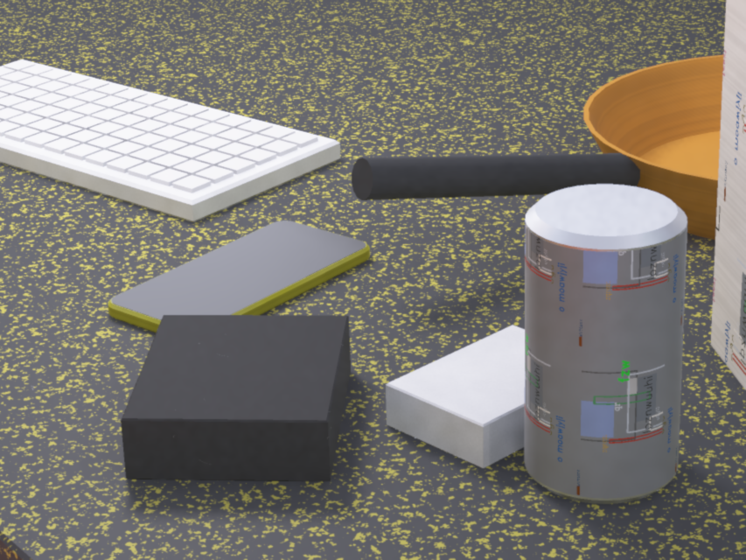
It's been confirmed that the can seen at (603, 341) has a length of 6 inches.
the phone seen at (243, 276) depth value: 46.9 inches.
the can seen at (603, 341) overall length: 6 inches.
